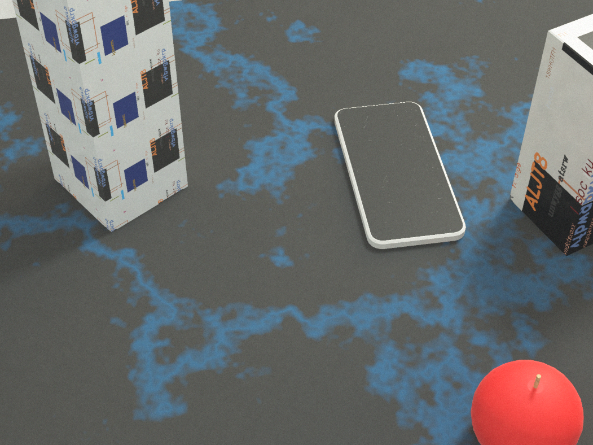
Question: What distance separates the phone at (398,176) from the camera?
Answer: 749 mm

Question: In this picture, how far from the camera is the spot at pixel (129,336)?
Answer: 657 mm

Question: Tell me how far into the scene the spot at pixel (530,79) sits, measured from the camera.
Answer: 839 mm

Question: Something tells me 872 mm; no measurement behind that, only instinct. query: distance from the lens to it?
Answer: 839 mm

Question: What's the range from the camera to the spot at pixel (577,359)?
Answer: 648 mm

